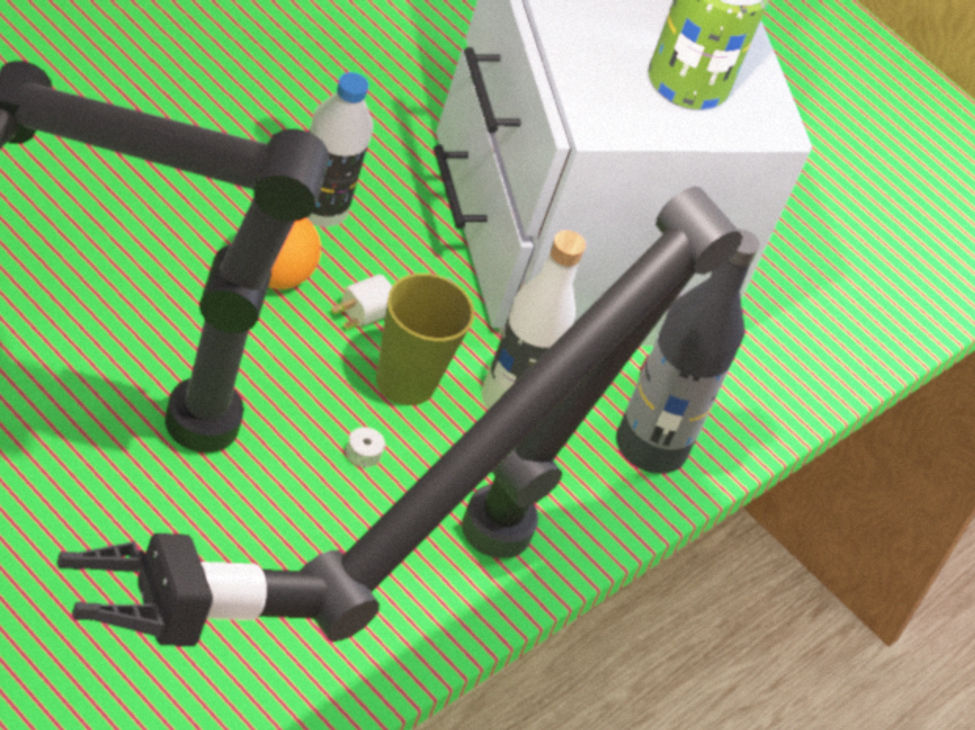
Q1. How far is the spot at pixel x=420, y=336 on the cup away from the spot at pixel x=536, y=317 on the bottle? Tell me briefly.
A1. They're about 0.11 meters apart.

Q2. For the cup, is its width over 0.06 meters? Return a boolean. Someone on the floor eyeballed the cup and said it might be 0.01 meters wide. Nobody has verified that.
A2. True.

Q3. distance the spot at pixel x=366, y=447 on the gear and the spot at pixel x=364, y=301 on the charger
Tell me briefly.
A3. My estimate is 0.17 meters.

